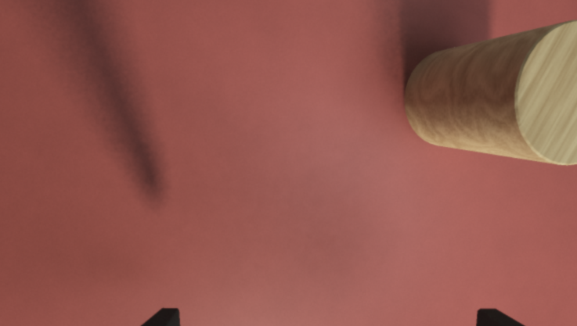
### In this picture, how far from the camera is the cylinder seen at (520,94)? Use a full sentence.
In camera coordinates, the cylinder seen at (520,94) has a depth of 109 millimetres.

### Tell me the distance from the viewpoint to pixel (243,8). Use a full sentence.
Seen from the camera, pixel (243,8) lies at a depth of 145 millimetres.

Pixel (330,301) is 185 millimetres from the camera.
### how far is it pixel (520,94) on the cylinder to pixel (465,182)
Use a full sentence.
The Euclidean distance from pixel (520,94) on the cylinder to pixel (465,182) measures 85 millimetres.

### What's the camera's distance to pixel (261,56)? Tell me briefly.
Pixel (261,56) sits 160 millimetres from the camera.

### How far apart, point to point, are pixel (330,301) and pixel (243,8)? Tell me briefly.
As the crow flies, pixel (330,301) to pixel (243,8) is 140 millimetres.

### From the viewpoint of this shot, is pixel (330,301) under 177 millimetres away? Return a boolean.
False

